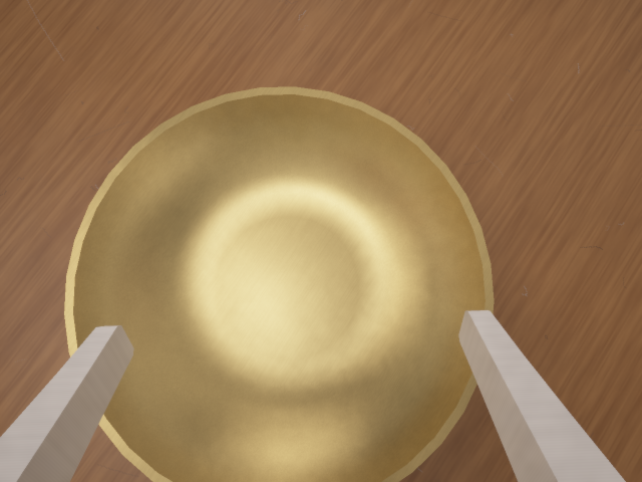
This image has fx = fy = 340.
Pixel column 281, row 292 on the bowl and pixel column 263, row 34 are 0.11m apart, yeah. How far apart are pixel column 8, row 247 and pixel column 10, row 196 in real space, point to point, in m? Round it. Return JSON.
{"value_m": 0.02}
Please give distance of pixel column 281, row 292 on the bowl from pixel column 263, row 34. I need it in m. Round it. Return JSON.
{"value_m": 0.11}
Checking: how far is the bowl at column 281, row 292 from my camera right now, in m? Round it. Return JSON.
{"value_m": 0.13}
